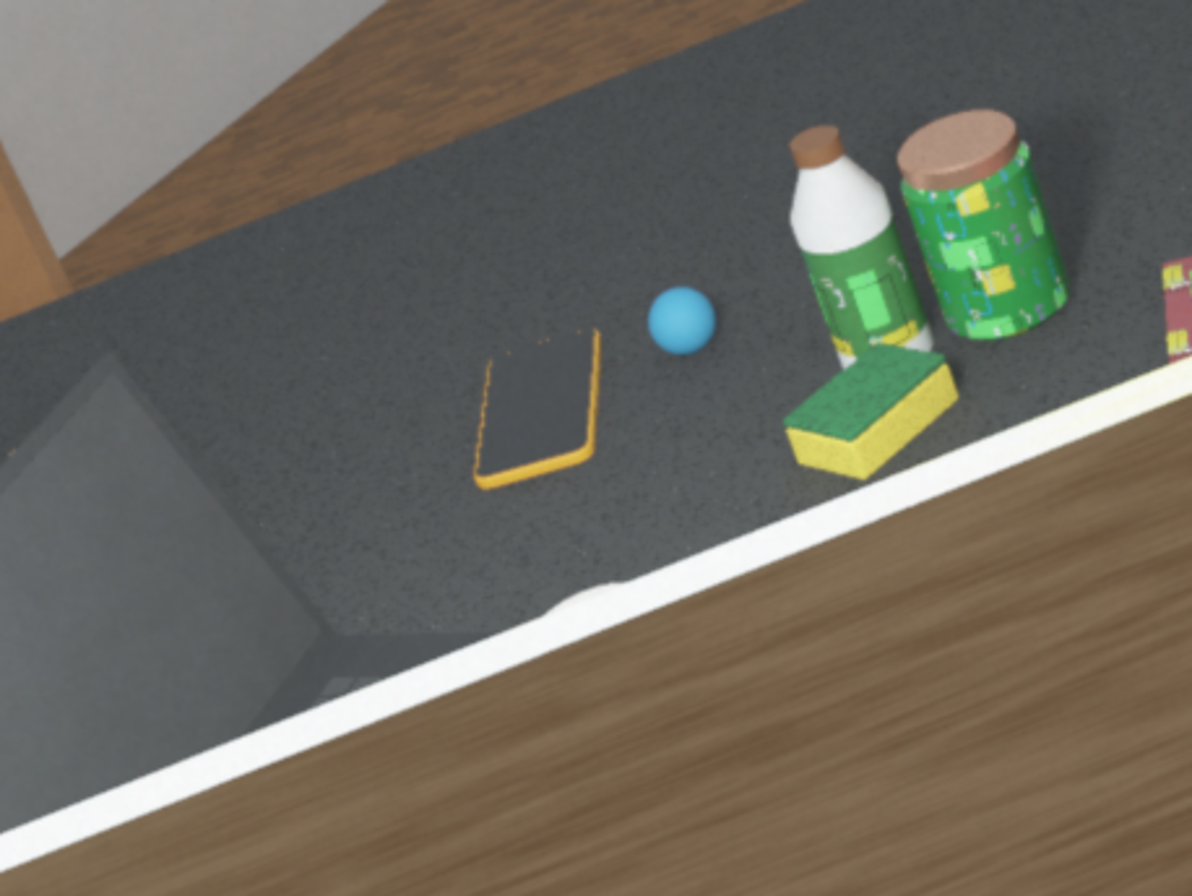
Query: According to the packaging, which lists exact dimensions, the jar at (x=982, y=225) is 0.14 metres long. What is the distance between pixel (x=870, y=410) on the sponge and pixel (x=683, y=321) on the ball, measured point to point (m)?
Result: 0.22
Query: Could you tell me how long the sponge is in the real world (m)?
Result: 0.1
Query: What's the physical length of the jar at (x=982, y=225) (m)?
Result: 0.14
